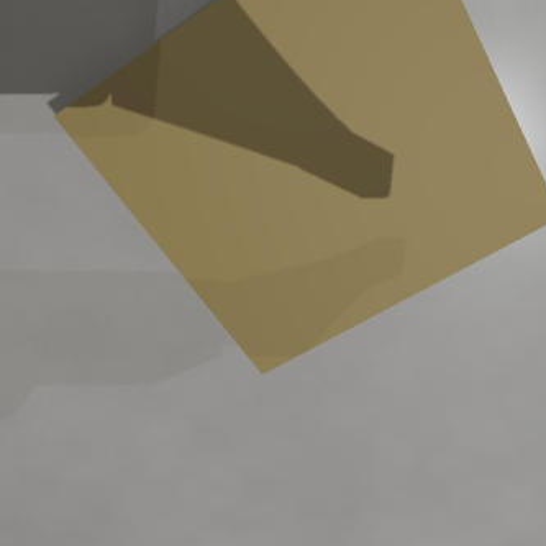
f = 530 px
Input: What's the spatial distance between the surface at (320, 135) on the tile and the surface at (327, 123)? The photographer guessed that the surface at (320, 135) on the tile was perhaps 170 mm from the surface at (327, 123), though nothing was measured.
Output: 3 mm
